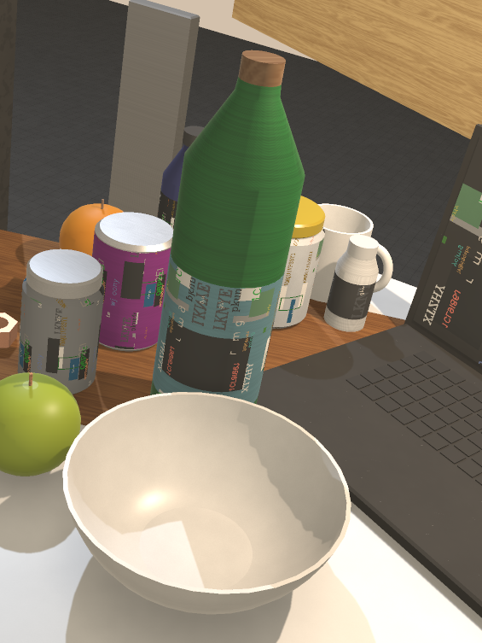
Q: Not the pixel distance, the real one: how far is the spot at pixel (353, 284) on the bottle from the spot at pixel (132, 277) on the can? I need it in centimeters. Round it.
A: 24
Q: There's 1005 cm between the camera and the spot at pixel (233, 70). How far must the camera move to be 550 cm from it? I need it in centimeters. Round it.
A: 455
